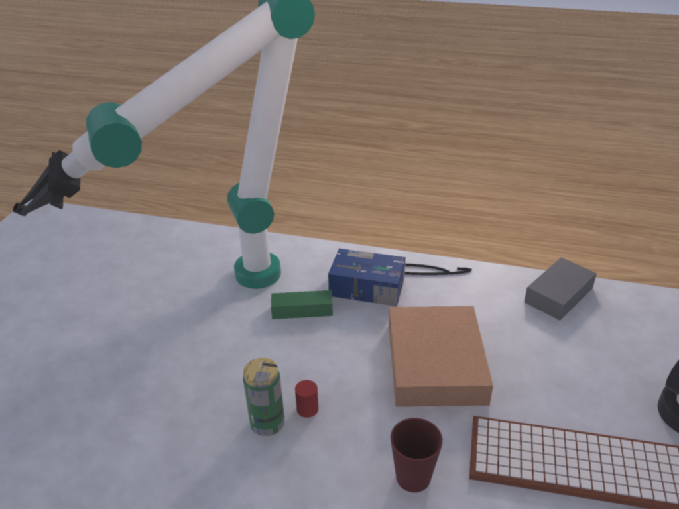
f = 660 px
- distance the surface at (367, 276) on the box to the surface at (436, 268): 8.2 inches.
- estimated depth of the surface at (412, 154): 130.3 inches.
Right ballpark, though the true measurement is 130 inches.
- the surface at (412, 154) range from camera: 130 inches.
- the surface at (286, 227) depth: 110.8 inches.
